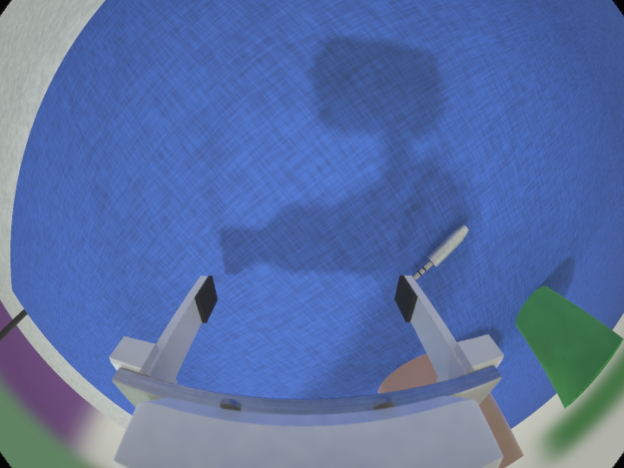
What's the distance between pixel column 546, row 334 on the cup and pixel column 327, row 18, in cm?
25.5 centimetres
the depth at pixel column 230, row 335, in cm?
14.2 centimetres
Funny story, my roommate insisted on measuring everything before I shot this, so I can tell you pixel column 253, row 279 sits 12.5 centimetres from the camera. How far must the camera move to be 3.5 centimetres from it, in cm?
9 centimetres
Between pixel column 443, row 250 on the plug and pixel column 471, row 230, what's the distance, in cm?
2.6 centimetres
